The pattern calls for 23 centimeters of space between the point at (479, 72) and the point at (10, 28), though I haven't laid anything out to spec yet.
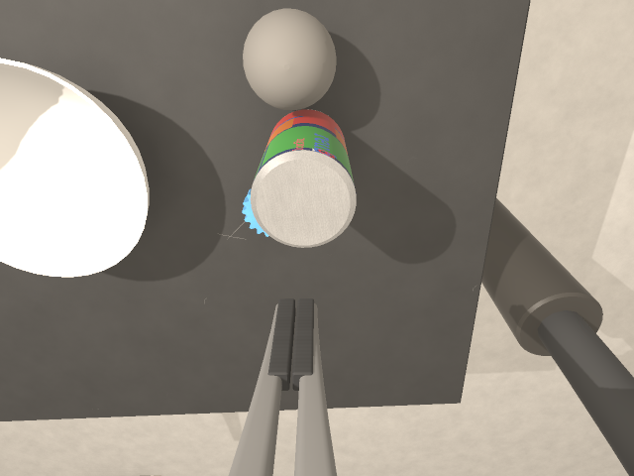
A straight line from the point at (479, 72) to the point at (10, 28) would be 36.8 centimeters long.
